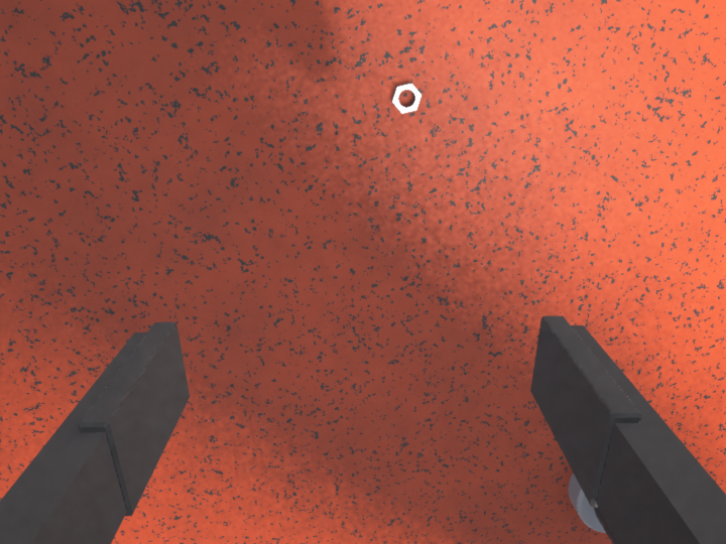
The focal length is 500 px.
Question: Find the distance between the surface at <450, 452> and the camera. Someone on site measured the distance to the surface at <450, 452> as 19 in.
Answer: Depth: 19 in.

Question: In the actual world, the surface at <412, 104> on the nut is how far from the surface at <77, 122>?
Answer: It comes to 9.3 in.

